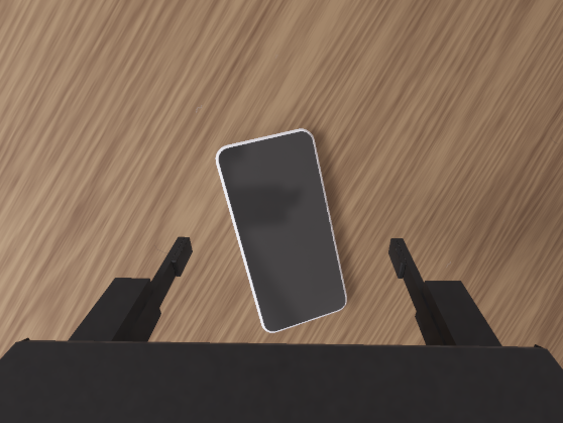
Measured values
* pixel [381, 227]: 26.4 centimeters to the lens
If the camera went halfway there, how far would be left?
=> Going by the figure you gave, it's 13.2 centimeters.
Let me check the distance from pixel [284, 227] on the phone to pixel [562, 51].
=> I get 30.1 centimeters.
